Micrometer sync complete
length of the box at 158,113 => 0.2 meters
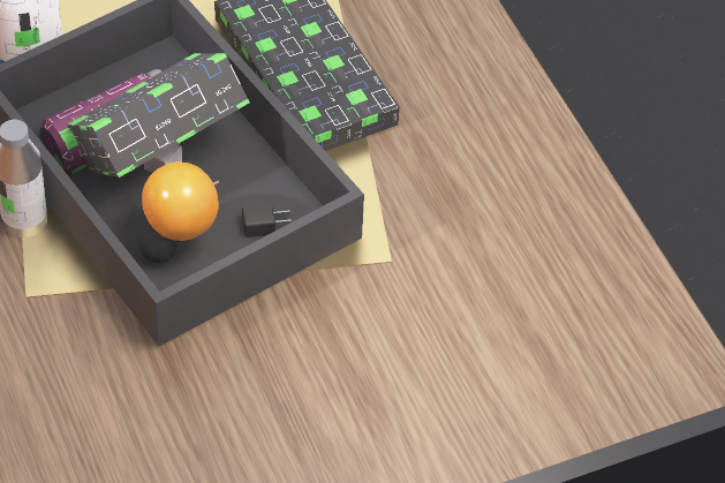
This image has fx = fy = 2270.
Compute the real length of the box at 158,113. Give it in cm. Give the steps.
Actual size ≈ 20.0 cm (from the question)
So the length is 20.0 cm.
